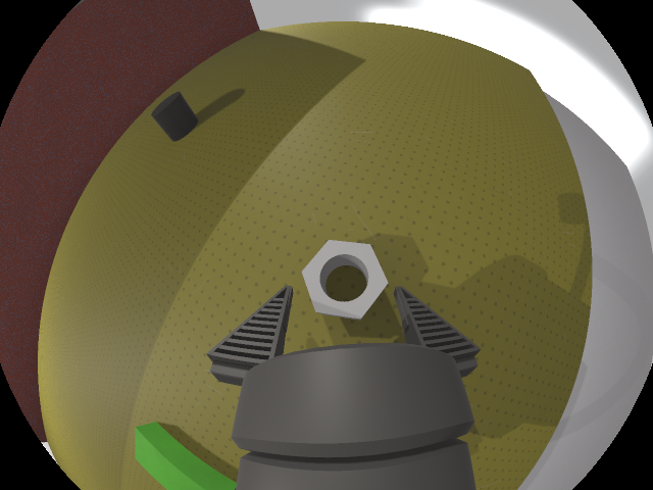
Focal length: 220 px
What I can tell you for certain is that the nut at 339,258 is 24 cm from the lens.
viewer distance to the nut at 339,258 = 24 cm.
